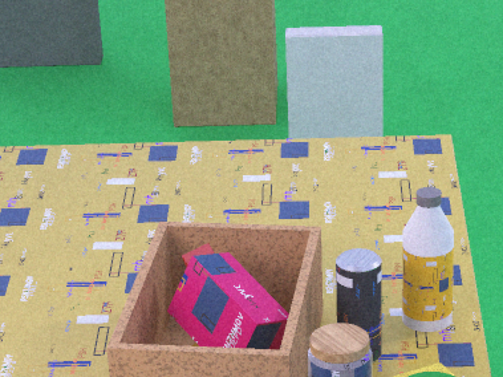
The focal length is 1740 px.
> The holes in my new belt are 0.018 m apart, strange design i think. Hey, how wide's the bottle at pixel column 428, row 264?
Maybe 0.06 m.
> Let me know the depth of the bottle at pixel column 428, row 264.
That's 2.08 m.
